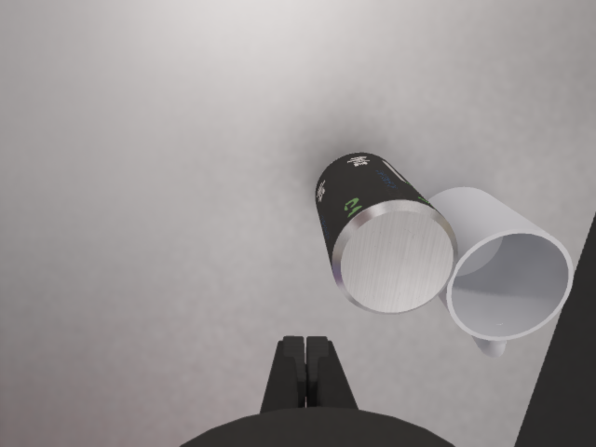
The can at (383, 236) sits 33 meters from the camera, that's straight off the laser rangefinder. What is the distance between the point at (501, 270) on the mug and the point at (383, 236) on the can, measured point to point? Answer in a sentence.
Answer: My estimate is 0.172 meters.
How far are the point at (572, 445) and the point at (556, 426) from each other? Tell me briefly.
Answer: 0.11 meters or so.
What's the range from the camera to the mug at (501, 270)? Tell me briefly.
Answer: About 0.34 meters from the camera.
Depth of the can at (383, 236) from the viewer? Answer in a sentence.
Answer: I think there's been a mix-up: it looks like 0.217 meters, not 33 meters.
